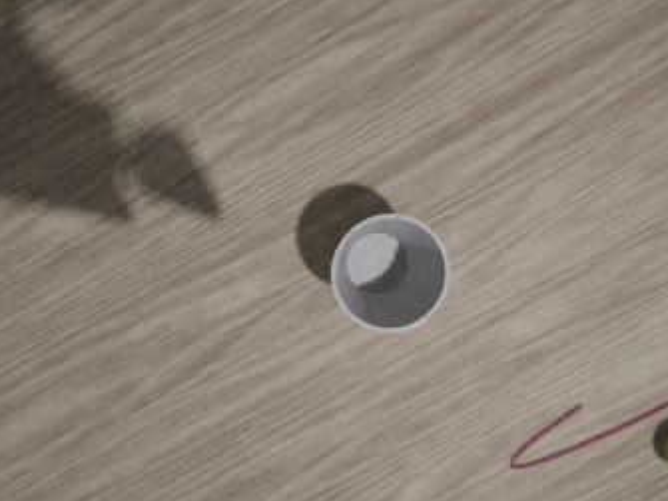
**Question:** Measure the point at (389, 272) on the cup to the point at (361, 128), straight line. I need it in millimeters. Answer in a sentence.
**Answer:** A string stretched from the point at (389, 272) on the cup to the point at (361, 128) would measure 118 mm.

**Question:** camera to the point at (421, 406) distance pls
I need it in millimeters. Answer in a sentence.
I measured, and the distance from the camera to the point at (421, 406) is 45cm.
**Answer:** Relative to the camera, the point at (421, 406) sits at a depth of 450 mm.

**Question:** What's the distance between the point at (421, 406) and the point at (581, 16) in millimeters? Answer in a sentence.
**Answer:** The distance from the point at (421, 406) to the point at (581, 16) is 340 mm.

